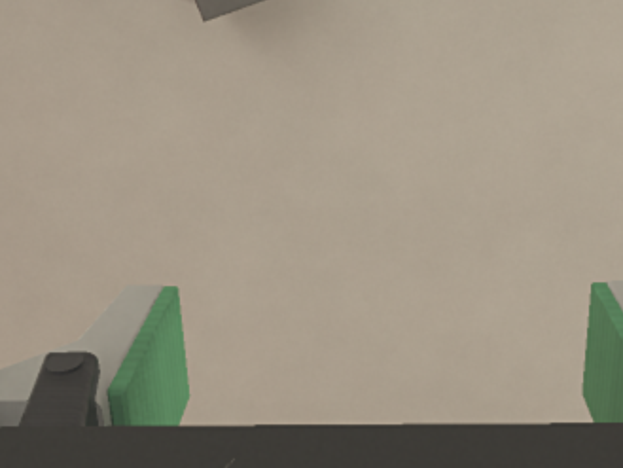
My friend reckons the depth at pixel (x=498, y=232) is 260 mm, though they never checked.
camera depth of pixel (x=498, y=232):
265 mm.
